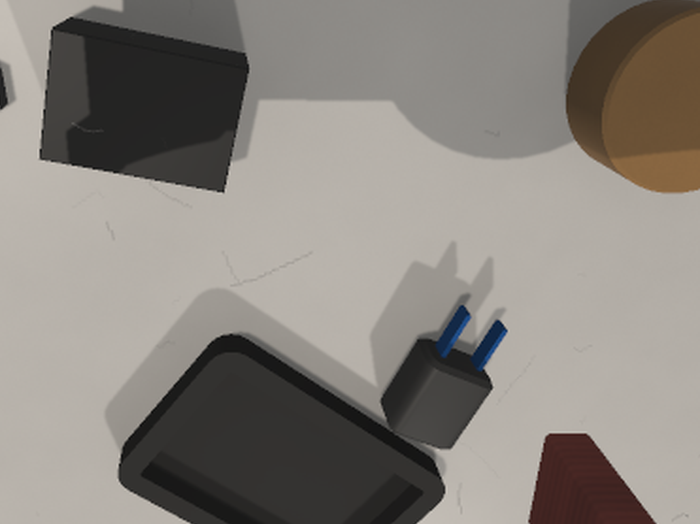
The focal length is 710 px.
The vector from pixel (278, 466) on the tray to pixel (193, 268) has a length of 0.077 m.
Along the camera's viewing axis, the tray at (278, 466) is 0.239 m out.
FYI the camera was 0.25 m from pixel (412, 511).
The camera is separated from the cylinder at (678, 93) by 0.188 m.
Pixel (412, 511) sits 0.25 m from the camera.
